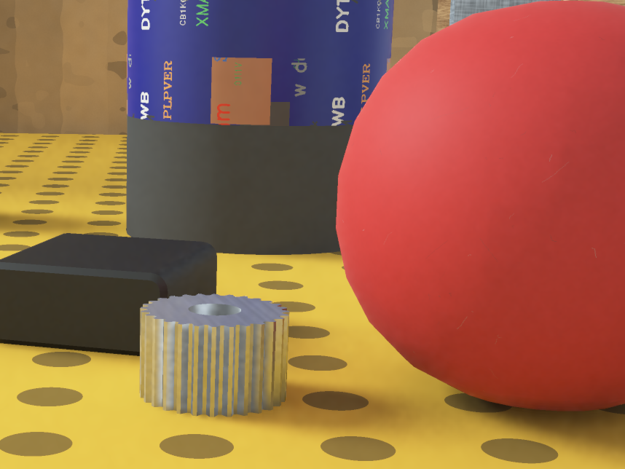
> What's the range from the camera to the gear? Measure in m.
0.213
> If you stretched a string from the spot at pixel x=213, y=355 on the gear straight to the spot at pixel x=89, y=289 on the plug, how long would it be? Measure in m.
0.05
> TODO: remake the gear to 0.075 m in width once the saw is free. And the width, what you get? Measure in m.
0.027
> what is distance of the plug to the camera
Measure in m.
0.254
